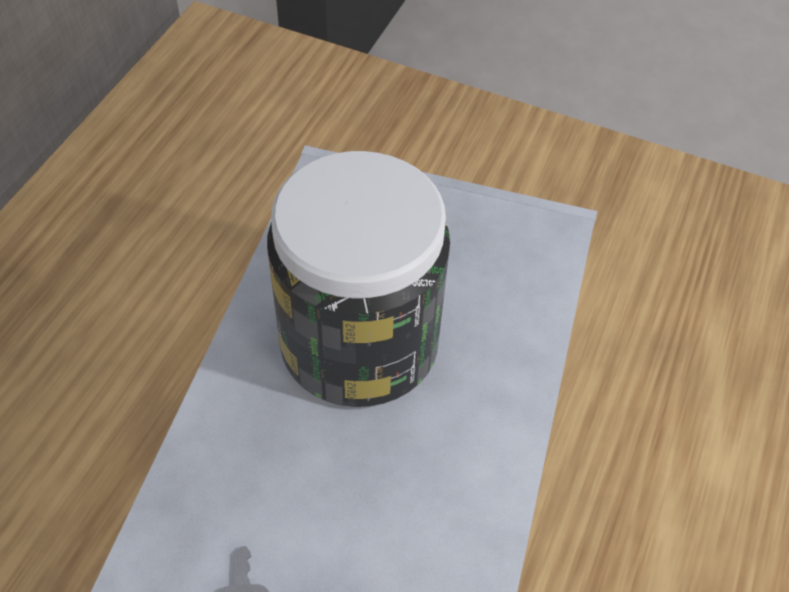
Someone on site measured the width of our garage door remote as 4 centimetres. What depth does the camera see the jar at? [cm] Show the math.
Real size ≈ 8.1 cm
Opposite edges: (271, 279), (445, 279)
Size in the image = 445 - 271 = 174 px
Focal length ≈ 940 px
Depth = focal length × real size / size in the image = 940 × 8.1 / 174 = 43.8 cm
